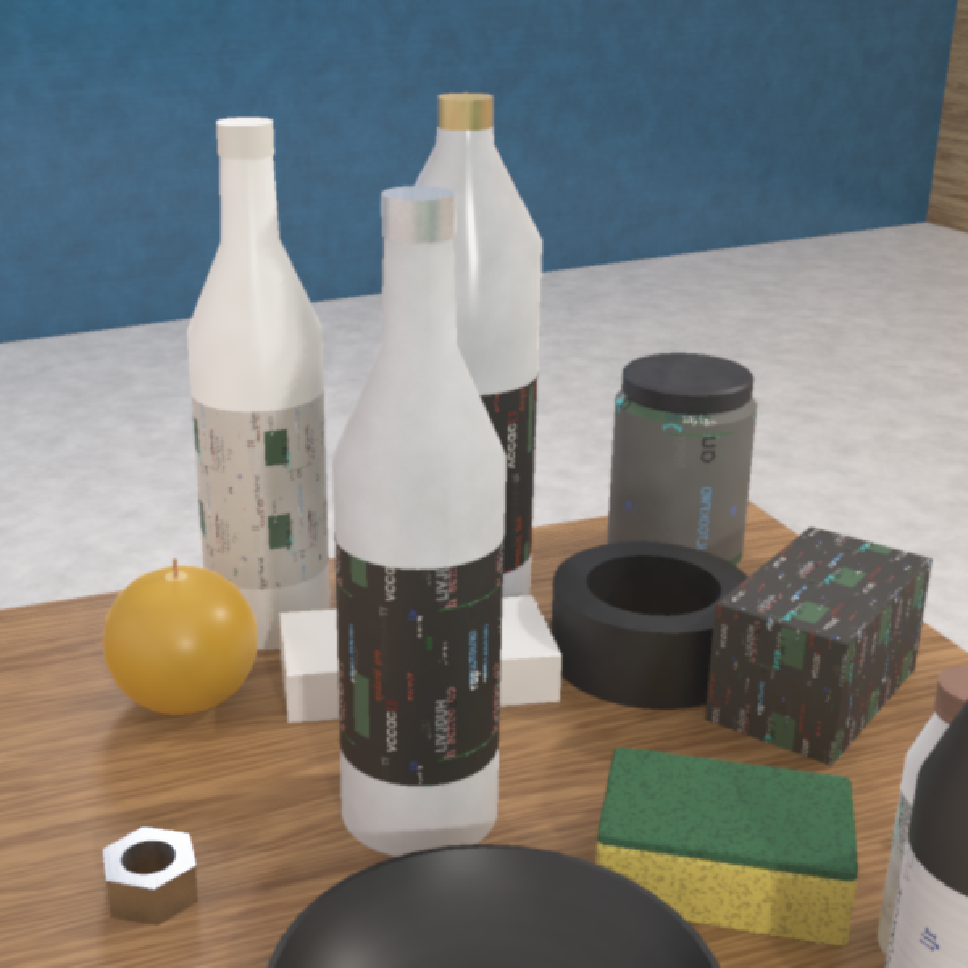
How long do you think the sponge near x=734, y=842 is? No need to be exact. About 11 centimetres.
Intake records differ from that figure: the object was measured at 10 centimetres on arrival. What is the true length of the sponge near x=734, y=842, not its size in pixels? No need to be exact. 10 centimetres.
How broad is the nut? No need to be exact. About 3 centimetres.
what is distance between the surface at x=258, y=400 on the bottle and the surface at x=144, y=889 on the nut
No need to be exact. About 26 centimetres.
